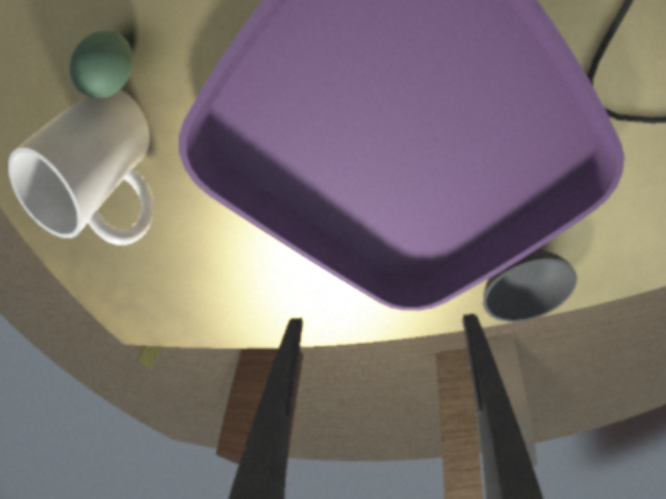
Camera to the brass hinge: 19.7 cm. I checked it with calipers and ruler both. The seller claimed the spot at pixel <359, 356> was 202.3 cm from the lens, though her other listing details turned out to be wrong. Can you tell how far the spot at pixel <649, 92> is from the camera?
14.6 cm
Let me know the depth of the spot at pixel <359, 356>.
182 cm
